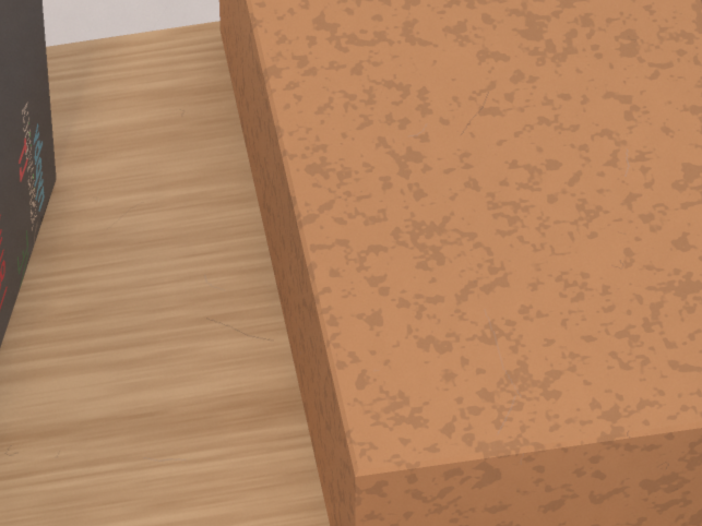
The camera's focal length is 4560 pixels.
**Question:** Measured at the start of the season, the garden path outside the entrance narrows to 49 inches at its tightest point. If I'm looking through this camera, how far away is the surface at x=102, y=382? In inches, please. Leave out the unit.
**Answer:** 36

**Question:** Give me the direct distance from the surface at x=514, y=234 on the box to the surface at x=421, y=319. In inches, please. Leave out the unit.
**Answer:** 1

